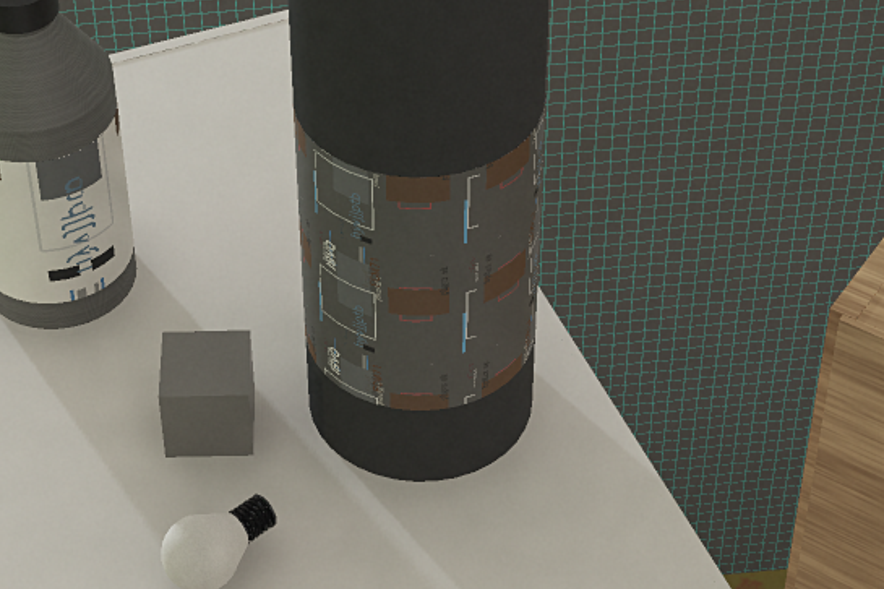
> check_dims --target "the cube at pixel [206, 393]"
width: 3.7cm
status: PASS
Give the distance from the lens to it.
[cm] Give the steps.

True size = 3.7 cm (your figure)
Edge pixels: (159, 394), (253, 392)
Size in pixels = √((253 − 159)² + (394 − 392)²) = 94 px
Focal length ≈ 2280 px
Depth = focal length × true size ÷ size in pixels = 2280 × 3.7 ÷ 94 = 89.7 cm
